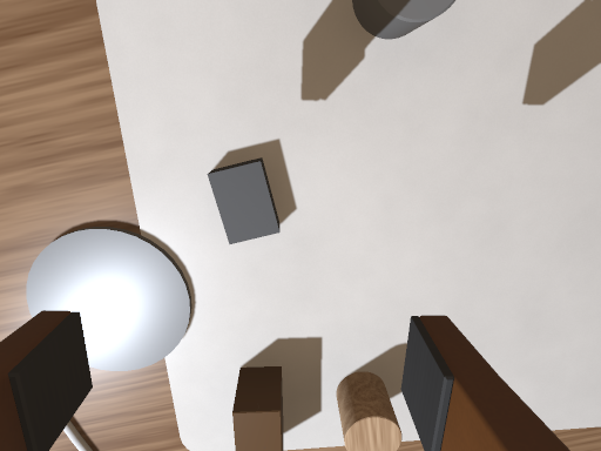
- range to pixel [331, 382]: 0.235 metres
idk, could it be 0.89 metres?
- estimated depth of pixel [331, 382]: 0.235 metres
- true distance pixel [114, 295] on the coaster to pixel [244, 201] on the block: 0.092 metres
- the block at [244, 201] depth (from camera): 0.185 metres
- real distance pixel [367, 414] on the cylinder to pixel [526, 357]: 0.11 metres
